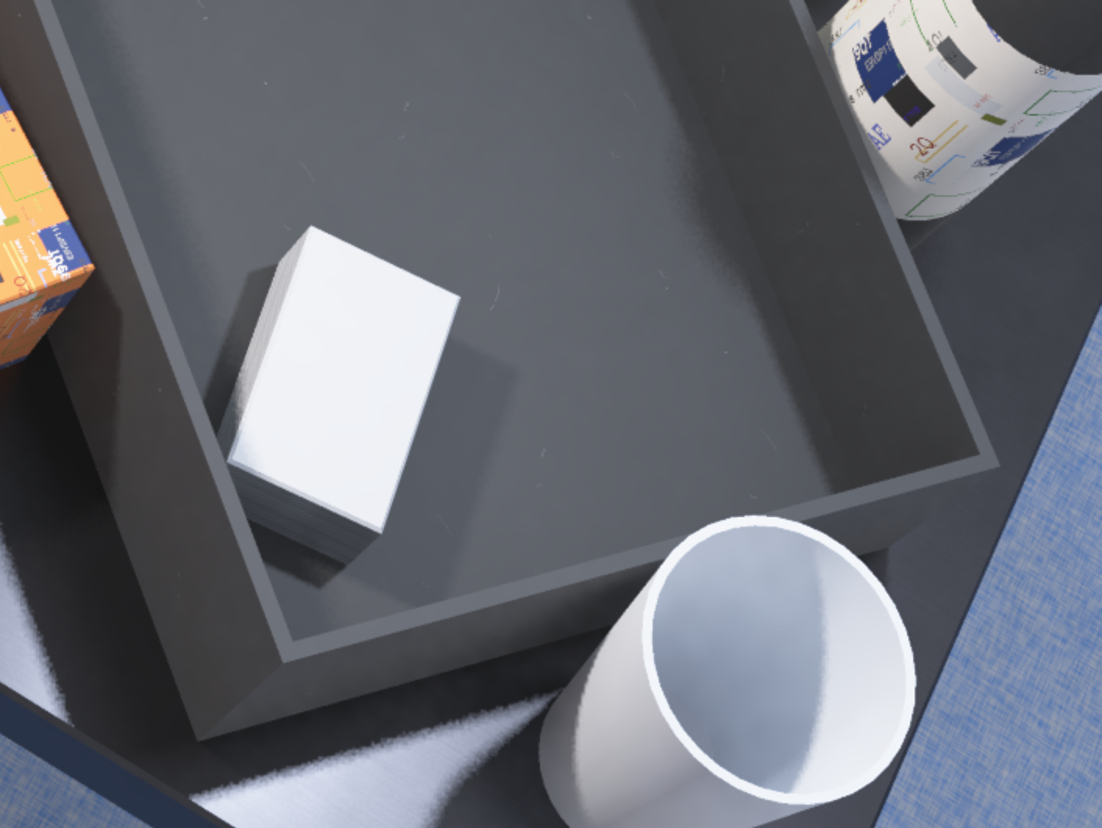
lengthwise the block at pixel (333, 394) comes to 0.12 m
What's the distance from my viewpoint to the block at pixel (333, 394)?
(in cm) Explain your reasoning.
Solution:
Physical span = 12.0 cm (given)
Edges: (282, 532), (380, 259)
Apparent span = √((380 − 282)² + (532 − 259)²) = 290 px
Focal length ≈ 4230 px
Distance from the camera = focal length × physical span ÷ apparent span = 4230 × 12.0 ÷ 290 = 175.0 cm
